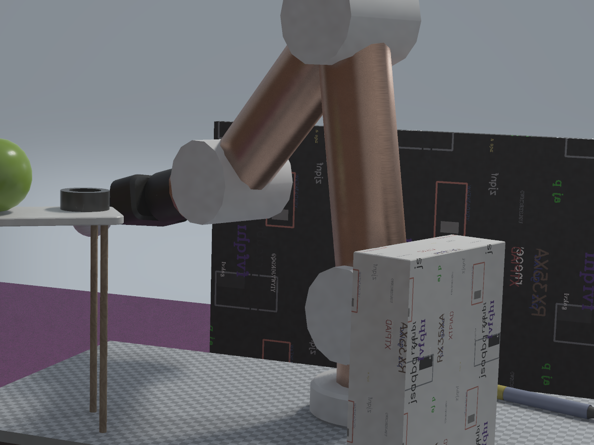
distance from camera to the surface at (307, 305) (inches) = 48
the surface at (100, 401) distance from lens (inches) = 45
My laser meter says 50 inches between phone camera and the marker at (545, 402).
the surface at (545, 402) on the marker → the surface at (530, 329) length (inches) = 17
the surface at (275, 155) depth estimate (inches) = 52
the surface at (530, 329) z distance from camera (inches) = 67
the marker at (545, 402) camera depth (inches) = 50
